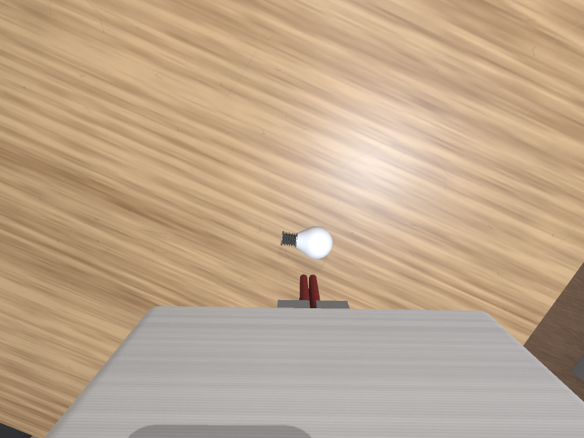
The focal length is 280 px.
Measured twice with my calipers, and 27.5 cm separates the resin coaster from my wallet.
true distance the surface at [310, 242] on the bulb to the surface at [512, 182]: 16 cm
